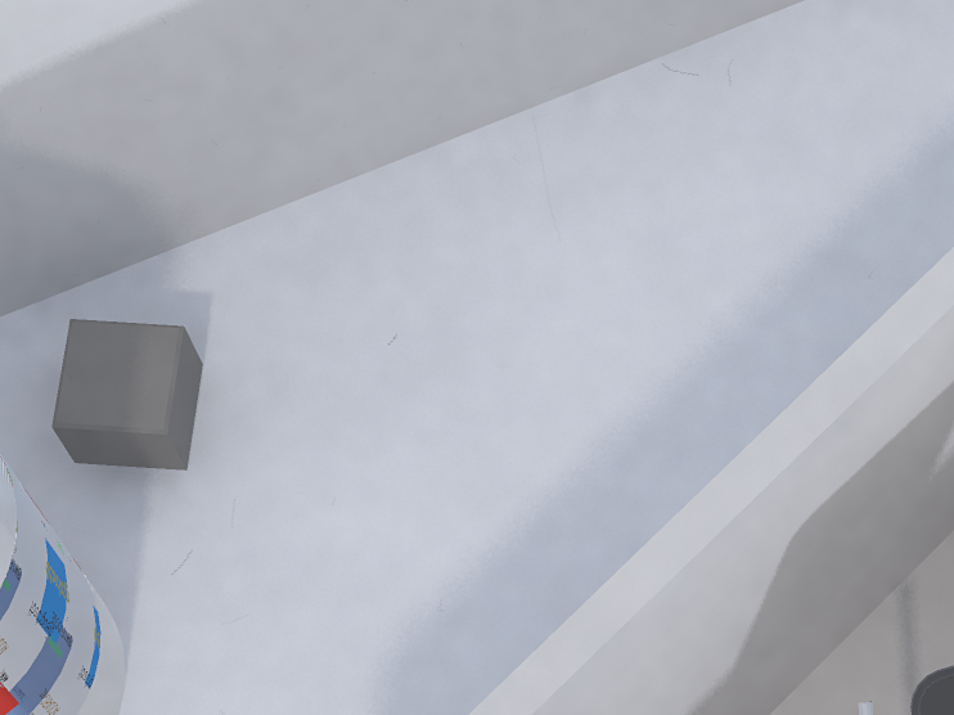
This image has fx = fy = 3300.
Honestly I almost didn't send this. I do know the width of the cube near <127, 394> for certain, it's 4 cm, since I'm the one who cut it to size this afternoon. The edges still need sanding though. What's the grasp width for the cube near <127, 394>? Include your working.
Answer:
Physical size = 4.0 cm (your figure)
There's nothing to calculate: the width is 4.0 cm.
